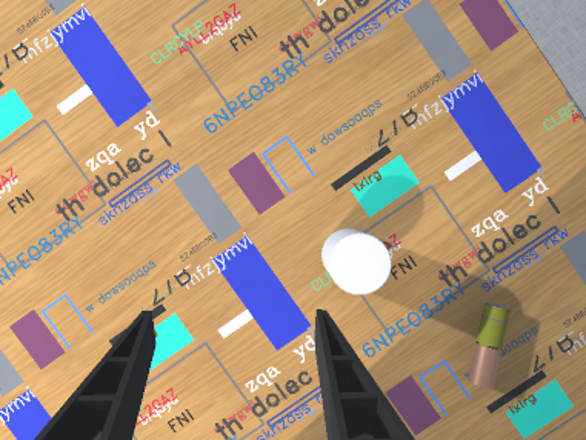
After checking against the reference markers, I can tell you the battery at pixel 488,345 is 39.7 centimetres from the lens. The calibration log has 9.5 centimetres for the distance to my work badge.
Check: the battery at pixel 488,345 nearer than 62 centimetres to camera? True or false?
True
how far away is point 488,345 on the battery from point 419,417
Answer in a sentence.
It comes to 8.3 centimetres.
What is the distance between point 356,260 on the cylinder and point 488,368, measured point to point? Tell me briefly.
Straight line: 14.8 centimetres.
